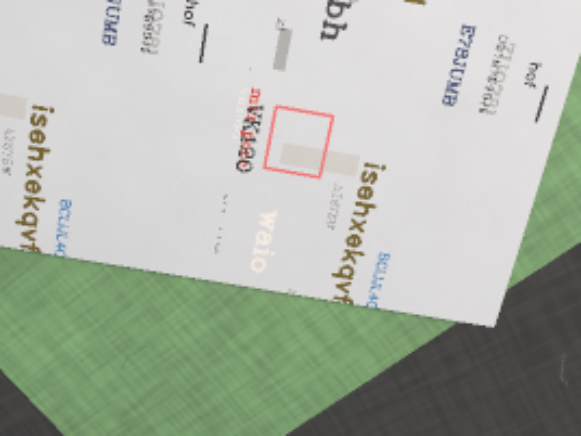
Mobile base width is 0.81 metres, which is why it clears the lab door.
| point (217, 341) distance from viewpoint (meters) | 0.308 |
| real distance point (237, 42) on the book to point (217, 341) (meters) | 0.107 |
